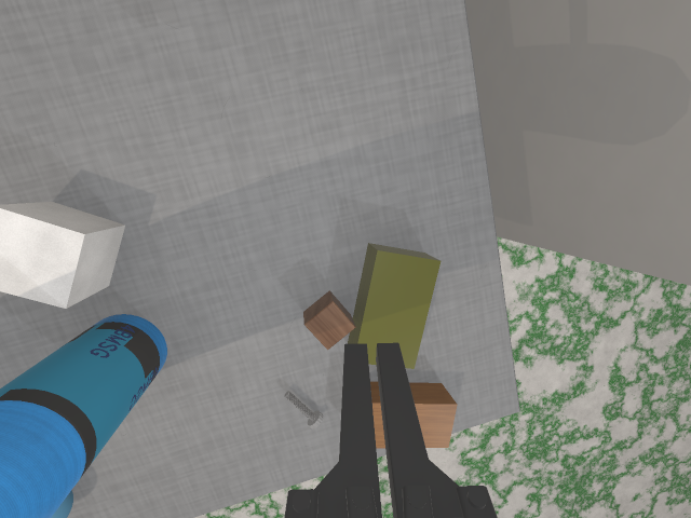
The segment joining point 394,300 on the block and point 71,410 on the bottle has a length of 19 cm.
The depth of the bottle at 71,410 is 16 cm.
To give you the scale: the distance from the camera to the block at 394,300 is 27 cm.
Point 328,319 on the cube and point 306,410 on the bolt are 10 cm apart.
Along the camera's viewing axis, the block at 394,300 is 27 cm out.
